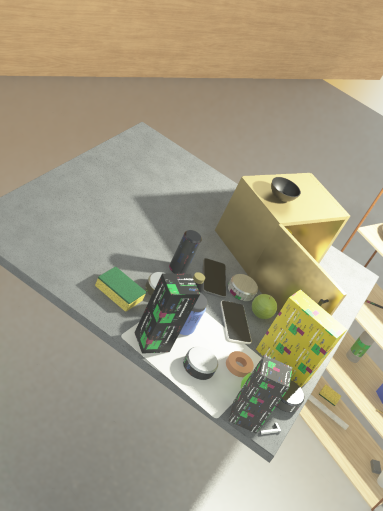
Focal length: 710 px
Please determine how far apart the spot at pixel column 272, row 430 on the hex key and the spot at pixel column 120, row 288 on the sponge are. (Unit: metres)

0.53 m

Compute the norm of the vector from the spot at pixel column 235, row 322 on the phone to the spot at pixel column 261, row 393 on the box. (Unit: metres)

0.36 m

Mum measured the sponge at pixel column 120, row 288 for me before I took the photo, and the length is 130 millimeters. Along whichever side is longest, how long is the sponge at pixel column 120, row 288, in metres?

0.13 m

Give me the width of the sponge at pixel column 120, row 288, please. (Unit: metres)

0.09 m

